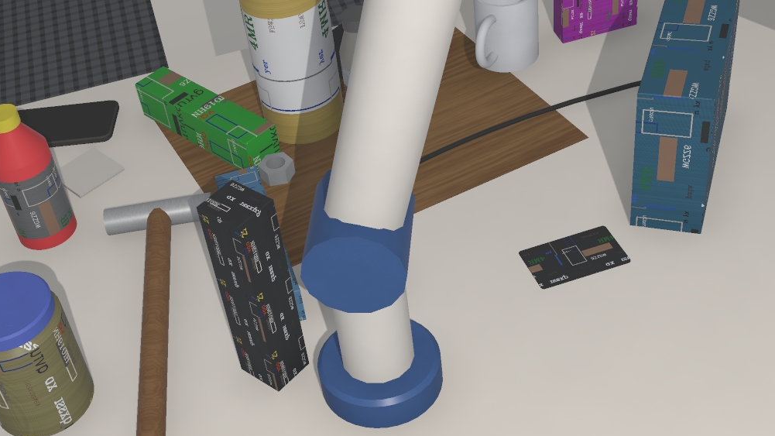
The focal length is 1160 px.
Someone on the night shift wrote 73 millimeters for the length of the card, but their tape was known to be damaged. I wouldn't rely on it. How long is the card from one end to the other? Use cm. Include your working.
Depth ≈ 105.9 cm
Edges: (529, 270), (617, 243)
Size in pixels = sqrt((617 - 529)^2 + (270 - 243)^2) = 92 px
Physical size = depth * size in pixels / focal length = 105.9 * 92 / 1160 = 8.4 cm
